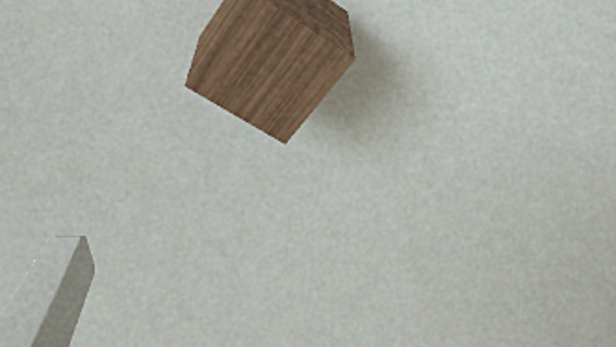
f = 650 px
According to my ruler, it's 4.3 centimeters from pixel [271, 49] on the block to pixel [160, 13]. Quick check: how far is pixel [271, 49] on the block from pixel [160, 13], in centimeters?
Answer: 4.3
